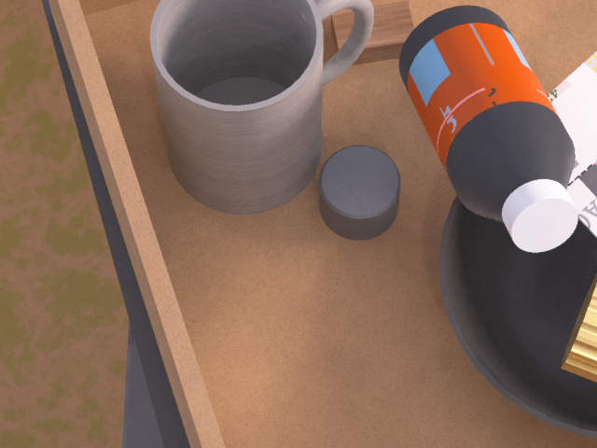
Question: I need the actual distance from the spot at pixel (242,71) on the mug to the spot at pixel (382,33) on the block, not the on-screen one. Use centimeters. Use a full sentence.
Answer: The segment joining the spot at pixel (242,71) on the mug and the spot at pixel (382,33) on the block has a length of 7.6 cm.

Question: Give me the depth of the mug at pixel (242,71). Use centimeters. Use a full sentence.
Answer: Measured from the camera, the mug at pixel (242,71) is 100 cm away.

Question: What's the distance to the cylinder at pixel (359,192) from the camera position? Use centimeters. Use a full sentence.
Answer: Measured from the camera, the cylinder at pixel (359,192) is 95 cm away.

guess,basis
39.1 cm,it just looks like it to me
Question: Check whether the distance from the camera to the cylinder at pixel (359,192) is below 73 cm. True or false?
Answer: False

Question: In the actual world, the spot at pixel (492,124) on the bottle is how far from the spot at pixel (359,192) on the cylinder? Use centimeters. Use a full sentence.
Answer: The straight-line distance between the spot at pixel (492,124) on the bottle and the spot at pixel (359,192) on the cylinder is 12.6 cm.

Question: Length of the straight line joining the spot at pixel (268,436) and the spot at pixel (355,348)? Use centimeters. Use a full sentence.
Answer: As the crow flies, the spot at pixel (268,436) to the spot at pixel (355,348) is 6.2 cm.

